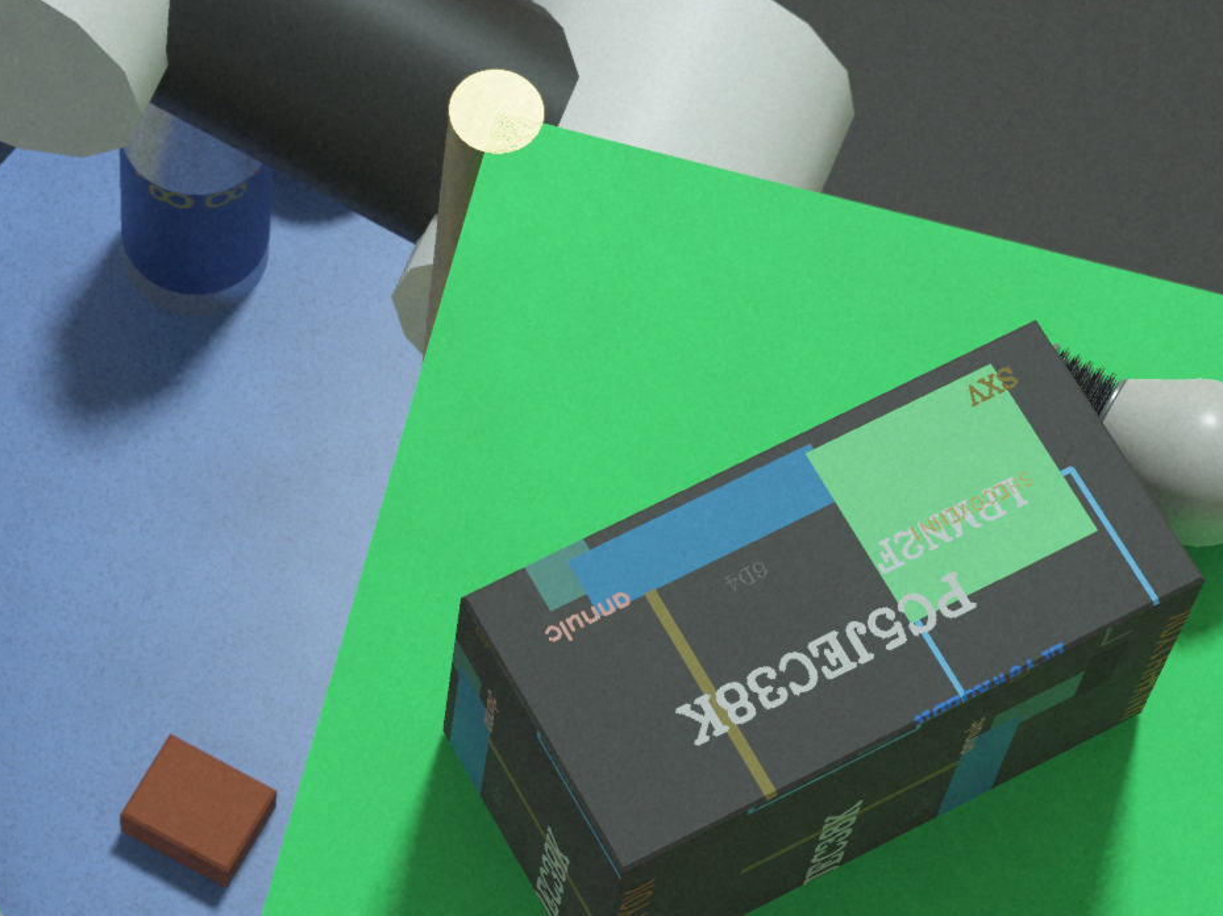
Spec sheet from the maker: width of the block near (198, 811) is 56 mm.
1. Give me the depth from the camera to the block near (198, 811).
about 2136 mm
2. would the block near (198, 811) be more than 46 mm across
yes
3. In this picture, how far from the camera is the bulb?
about 1402 mm
